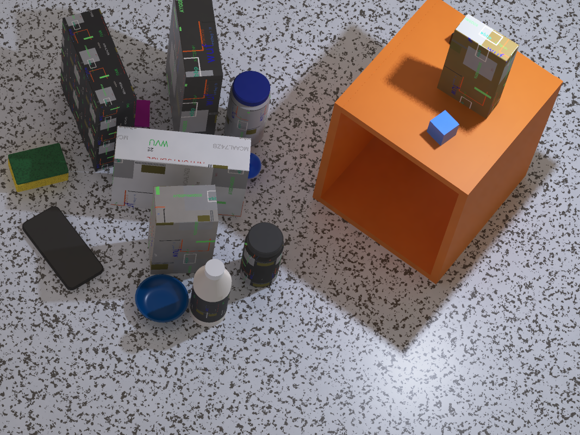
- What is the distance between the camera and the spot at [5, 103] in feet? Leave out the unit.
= 12.1
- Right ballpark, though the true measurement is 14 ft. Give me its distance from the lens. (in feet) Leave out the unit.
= 14
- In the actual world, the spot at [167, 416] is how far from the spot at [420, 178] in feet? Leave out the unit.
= 2.2
